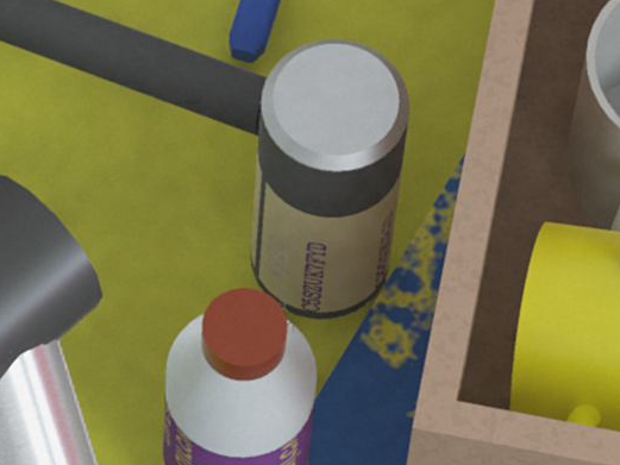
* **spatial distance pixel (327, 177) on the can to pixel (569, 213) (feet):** 0.5
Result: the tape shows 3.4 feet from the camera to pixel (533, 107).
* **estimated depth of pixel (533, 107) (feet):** 3.4
